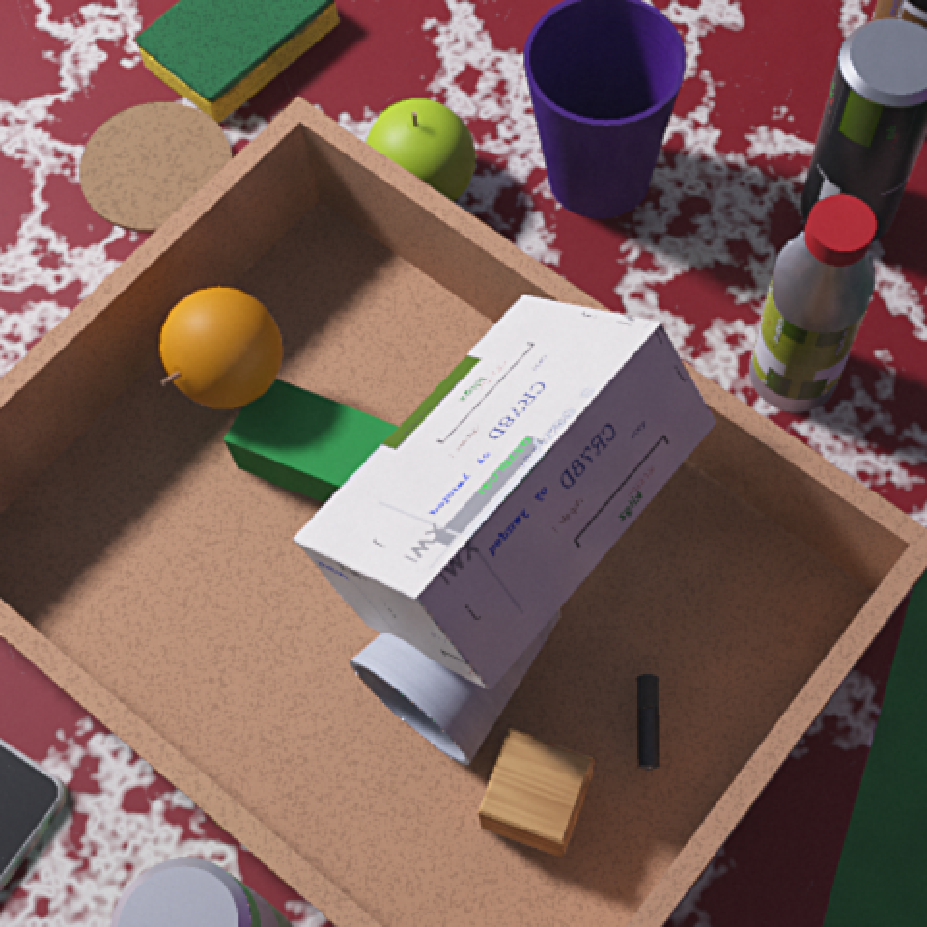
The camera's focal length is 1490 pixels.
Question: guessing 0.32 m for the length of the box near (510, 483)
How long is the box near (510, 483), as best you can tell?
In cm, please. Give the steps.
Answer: Distance ≈ 66.2 cm
Opposite edges: (377, 630), (659, 322)
Span in pixels = √((659 − 377)² + (630 − 322)²) = 418 px
Actual span = distance × span in pixels ÷ focal length = 66.2 × 418 ÷ 1490 = 18.6 cm
